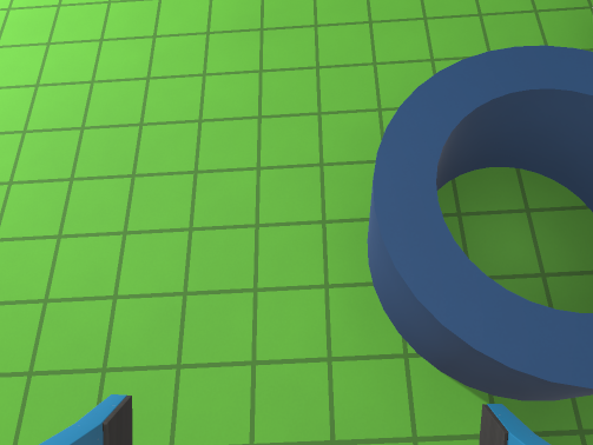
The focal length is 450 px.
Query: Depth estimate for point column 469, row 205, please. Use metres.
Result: approx. 0.183 metres
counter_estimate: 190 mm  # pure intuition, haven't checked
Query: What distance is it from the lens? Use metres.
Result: approx. 0.183 metres
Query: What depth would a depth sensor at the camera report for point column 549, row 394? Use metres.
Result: approx. 0.127 metres
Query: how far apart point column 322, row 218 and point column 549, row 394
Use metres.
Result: approx. 0.103 metres
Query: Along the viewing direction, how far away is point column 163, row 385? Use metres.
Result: approx. 0.166 metres
